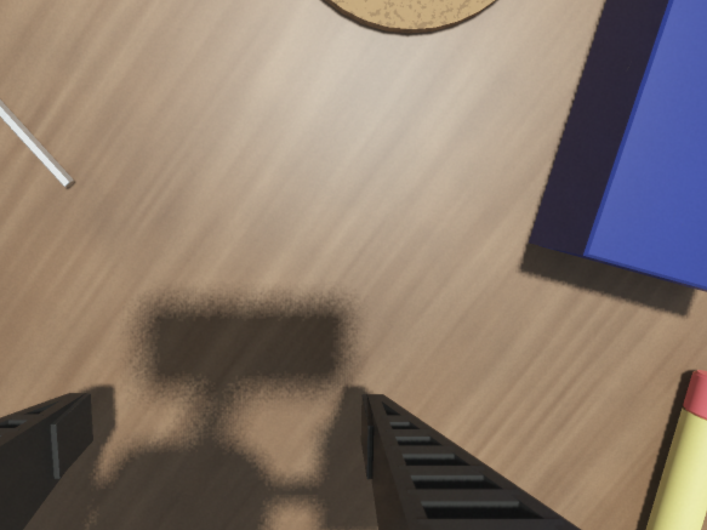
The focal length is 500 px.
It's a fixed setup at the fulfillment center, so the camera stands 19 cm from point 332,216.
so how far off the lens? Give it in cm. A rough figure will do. 19
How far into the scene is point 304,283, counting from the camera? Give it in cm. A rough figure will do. 19
